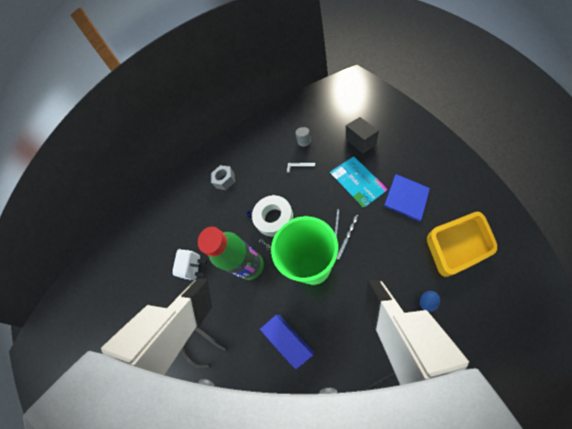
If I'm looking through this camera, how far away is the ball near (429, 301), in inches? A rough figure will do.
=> 10
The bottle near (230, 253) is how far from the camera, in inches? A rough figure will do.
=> 10
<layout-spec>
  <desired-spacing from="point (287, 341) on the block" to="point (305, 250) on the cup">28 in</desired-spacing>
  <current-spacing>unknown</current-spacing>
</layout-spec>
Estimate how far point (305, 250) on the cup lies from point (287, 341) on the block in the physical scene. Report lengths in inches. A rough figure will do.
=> 5
